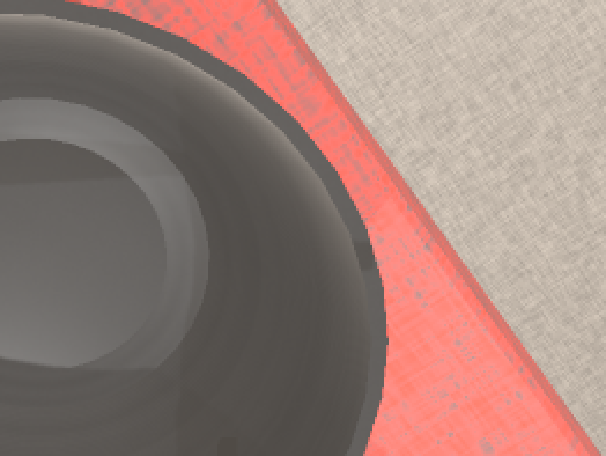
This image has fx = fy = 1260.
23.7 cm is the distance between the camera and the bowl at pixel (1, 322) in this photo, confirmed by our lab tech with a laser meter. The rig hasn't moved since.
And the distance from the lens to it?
23.7 cm
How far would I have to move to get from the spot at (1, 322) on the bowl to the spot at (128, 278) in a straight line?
2.6 cm
